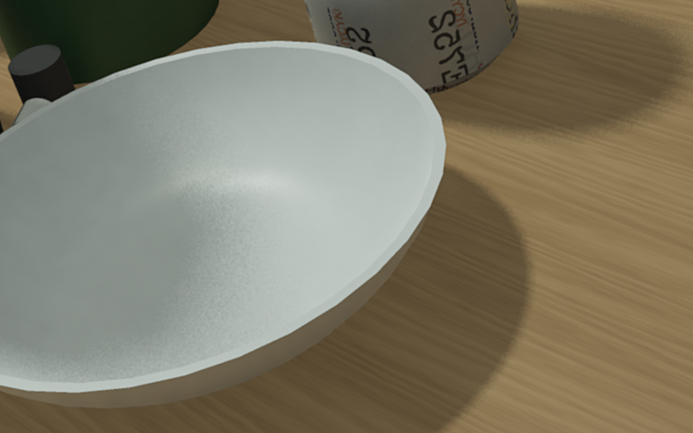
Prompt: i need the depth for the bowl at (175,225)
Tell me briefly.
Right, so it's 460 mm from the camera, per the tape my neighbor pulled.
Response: 460 mm from the camera.

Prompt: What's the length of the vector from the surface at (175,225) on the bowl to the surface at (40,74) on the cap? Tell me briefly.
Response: 95 mm

